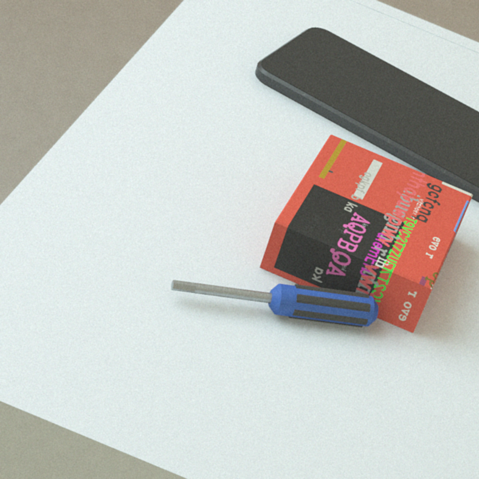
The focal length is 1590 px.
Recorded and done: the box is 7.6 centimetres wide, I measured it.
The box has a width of 7.6 centimetres.
